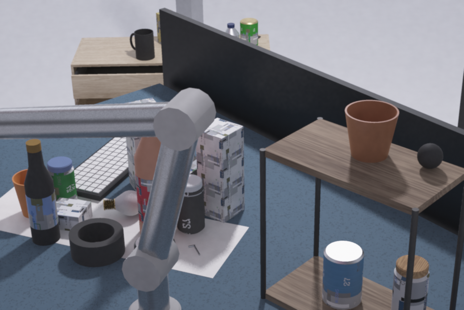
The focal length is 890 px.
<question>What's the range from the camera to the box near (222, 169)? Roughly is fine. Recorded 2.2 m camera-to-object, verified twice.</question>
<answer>2.2 m</answer>
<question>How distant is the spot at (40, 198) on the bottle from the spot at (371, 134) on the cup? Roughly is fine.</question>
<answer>about 0.8 m</answer>
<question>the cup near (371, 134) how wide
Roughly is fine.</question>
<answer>about 0.1 m</answer>
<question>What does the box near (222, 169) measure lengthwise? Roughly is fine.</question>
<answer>about 0.3 m</answer>
